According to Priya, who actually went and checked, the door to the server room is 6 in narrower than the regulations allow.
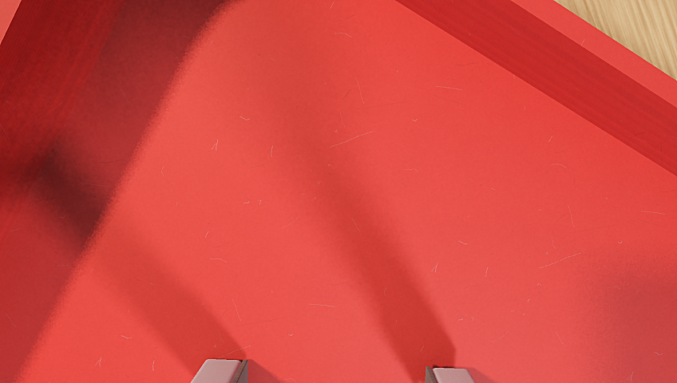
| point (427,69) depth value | 4 in |
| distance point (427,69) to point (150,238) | 4 in |
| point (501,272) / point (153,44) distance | 5 in |
